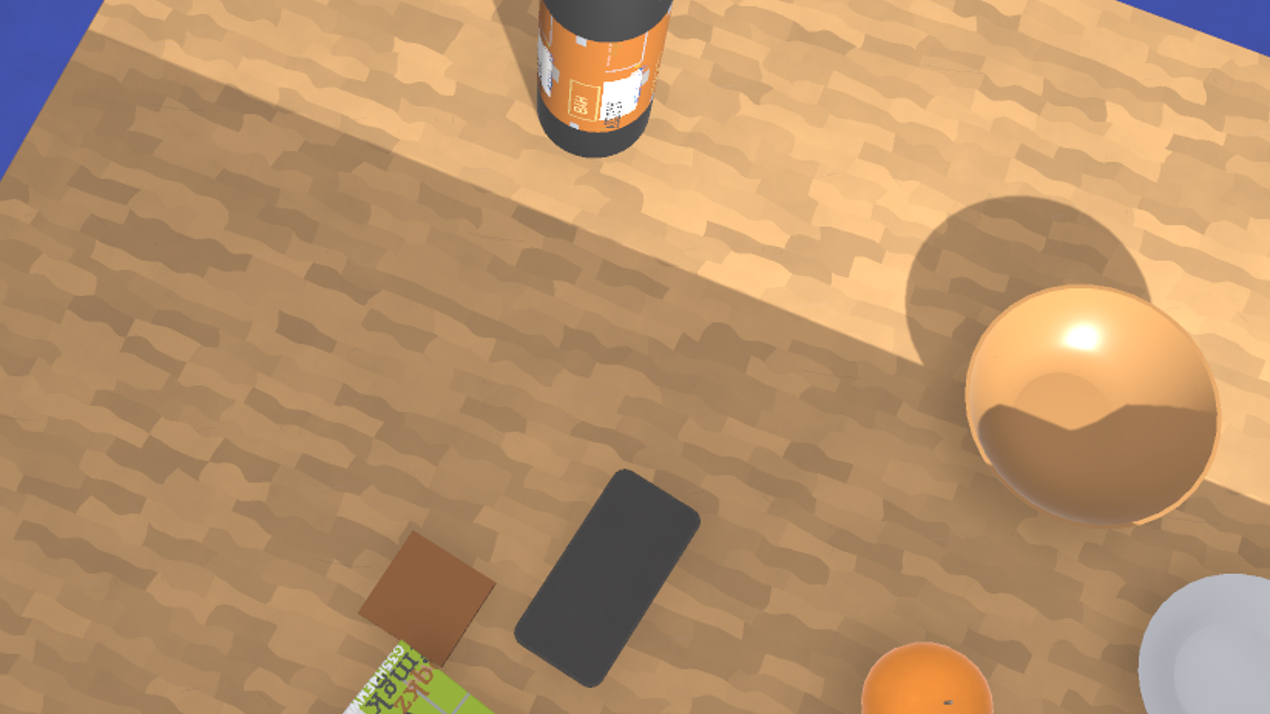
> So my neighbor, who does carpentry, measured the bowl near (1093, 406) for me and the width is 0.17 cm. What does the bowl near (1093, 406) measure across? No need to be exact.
It looks closer to 0.17 metres, so I'd double-check that 0.17 cm.
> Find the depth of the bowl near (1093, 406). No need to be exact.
Roughly 0.88 metres.
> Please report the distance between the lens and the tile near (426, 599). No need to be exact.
Roughly 0.85 metres.
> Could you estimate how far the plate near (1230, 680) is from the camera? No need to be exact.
Roughly 0.84 metres.
